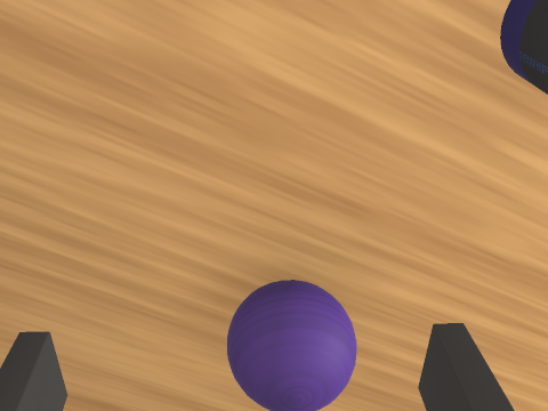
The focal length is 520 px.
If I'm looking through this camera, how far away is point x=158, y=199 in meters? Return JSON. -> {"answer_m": 0.222}
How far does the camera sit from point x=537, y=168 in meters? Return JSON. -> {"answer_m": 0.227}
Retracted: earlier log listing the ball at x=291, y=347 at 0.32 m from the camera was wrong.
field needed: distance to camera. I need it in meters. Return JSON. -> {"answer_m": 0.206}
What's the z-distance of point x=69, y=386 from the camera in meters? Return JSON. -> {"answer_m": 0.28}
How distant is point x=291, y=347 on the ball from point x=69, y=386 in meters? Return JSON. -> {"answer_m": 0.146}
